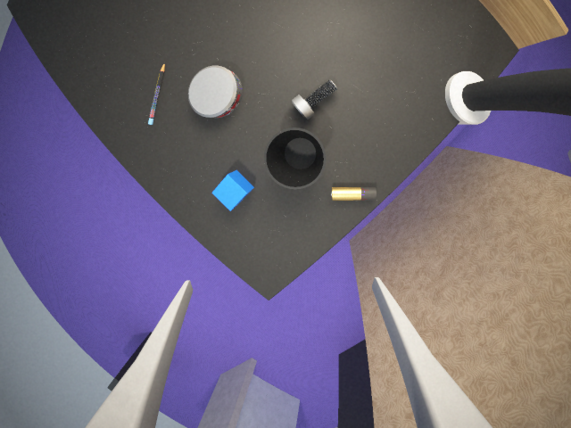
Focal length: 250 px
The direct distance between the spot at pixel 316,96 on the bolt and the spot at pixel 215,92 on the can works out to 15.2 cm.
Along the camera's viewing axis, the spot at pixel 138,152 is 42.4 cm out.
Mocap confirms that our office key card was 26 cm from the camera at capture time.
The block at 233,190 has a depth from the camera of 37.5 cm.
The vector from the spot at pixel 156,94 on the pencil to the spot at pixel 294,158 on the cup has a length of 28.2 cm.
